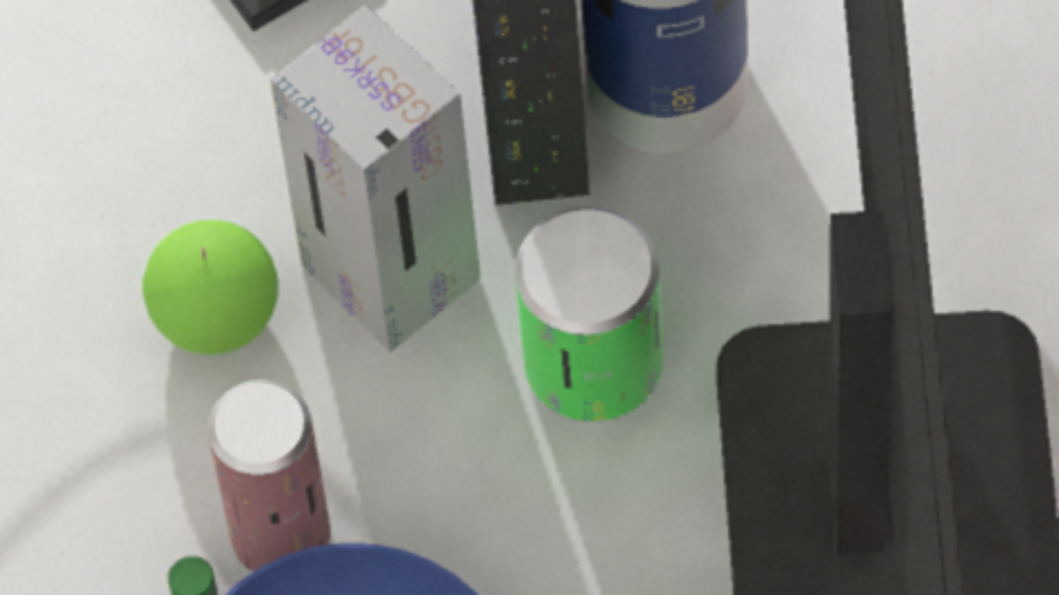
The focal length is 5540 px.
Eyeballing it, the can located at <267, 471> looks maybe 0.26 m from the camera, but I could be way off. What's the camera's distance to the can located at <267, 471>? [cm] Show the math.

True size ≈ 5.2 cm
Opposite edges: (218, 483), (318, 461)
Size in pixels = √((318 − 218)² + (483 − 461)²) = 102 px
Depth = focal length × true size / size in pixels = 5540 × 5.2 / 102 = 282.4 cm
